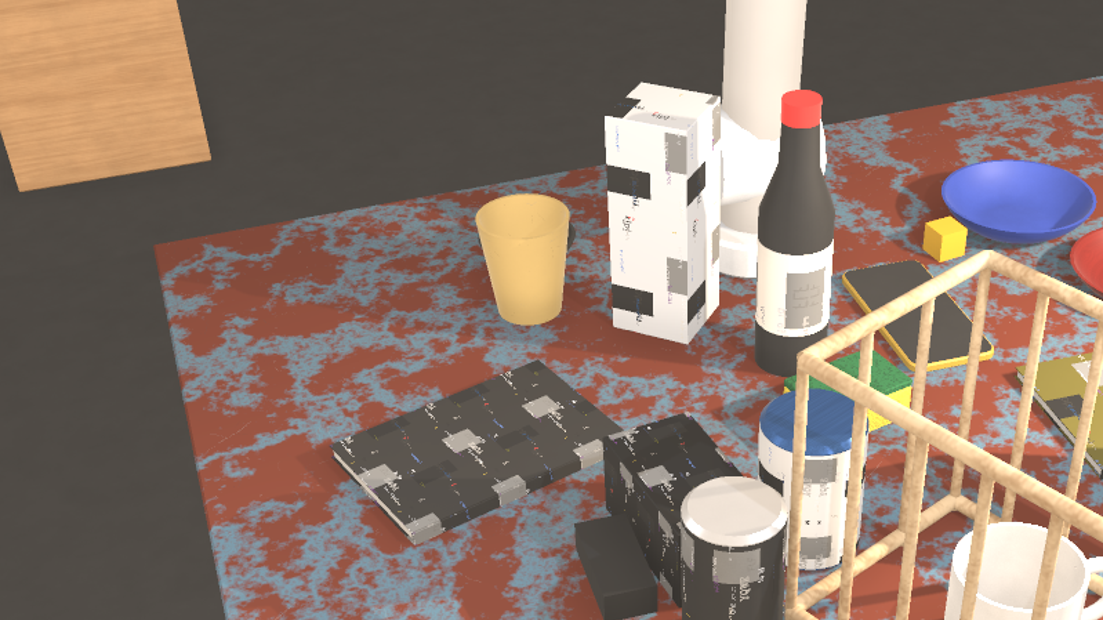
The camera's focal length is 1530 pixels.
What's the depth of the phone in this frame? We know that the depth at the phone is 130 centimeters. 130 centimeters.
